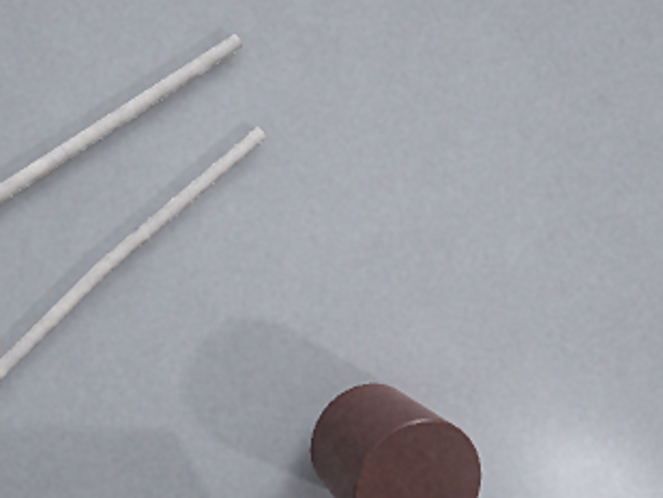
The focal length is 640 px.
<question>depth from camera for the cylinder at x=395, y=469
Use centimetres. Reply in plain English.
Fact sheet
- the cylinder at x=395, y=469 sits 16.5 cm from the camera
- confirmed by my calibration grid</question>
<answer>16.5 cm.</answer>
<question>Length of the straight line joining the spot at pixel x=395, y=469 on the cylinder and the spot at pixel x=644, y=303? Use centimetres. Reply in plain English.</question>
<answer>It comes to 12.7 cm.</answer>
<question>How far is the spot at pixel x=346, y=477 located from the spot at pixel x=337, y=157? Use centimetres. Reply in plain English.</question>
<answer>9.1 cm</answer>
